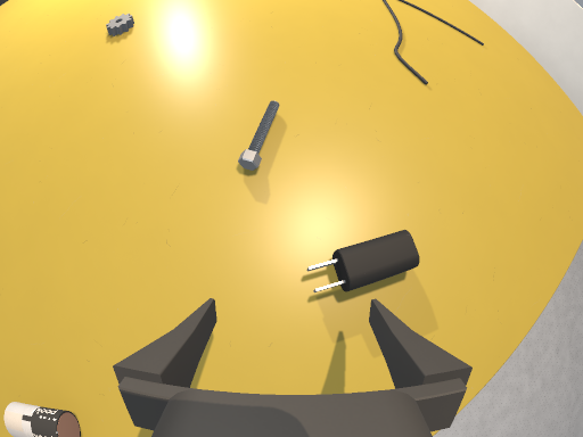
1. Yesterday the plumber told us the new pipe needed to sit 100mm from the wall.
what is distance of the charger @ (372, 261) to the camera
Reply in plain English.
In camera coordinates, the charger @ (372, 261) has a depth of 157mm.
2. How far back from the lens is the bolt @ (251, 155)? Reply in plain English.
The bolt @ (251, 155) has a depth from the camera of 184mm.
